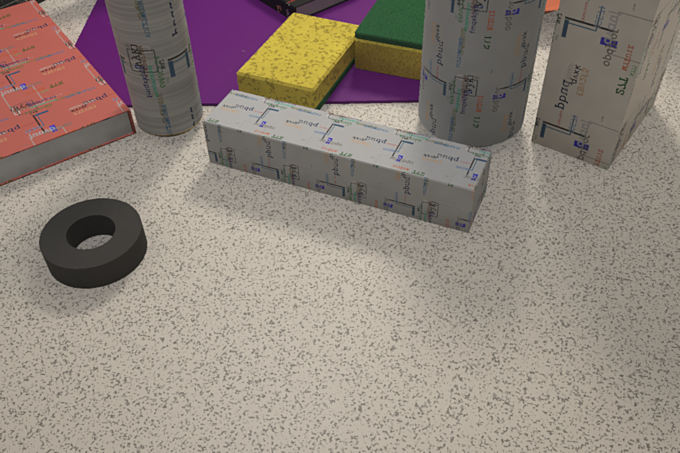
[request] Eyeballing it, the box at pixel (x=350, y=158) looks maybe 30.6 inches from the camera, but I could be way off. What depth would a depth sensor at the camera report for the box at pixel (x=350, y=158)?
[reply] 19.5 inches
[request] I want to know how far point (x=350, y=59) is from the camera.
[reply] 24.9 inches
